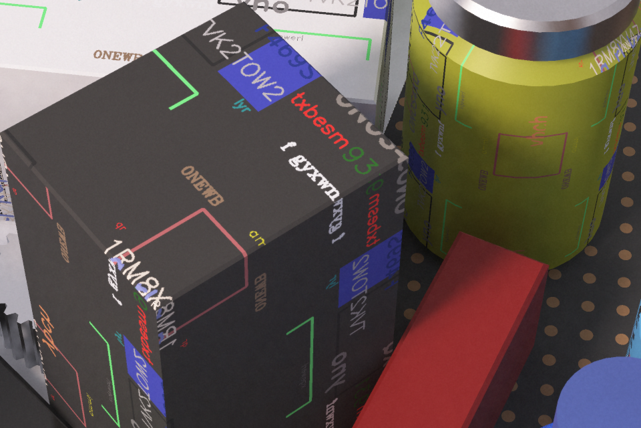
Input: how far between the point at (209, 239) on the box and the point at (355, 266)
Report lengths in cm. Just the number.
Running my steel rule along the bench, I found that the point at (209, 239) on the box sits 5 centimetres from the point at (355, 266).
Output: 5
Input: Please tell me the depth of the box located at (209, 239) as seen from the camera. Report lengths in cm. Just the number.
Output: 41.7
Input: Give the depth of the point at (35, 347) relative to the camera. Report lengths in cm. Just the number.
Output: 53.4
